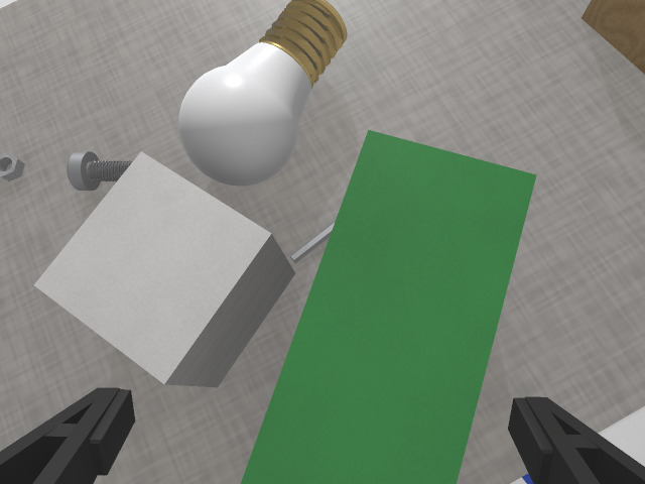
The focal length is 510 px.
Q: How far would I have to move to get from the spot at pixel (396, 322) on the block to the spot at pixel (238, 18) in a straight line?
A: Approx. 16.9 centimeters.
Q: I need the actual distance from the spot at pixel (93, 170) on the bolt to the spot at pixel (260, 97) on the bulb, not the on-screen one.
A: Approx. 7.8 centimeters.
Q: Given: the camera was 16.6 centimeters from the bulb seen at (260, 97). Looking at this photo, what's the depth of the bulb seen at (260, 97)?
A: 16.6 centimeters.
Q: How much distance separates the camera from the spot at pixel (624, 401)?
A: Approx. 16.6 centimeters.
